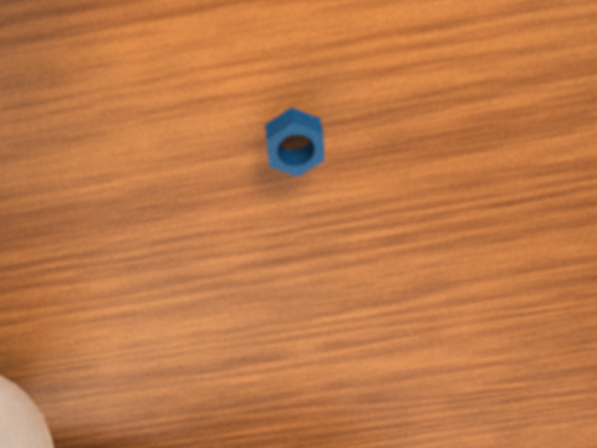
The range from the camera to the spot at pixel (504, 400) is 0.23 metres.
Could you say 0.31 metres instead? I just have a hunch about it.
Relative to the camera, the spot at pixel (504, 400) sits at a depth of 0.23 metres.
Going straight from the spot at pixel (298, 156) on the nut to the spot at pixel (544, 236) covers 0.08 metres.
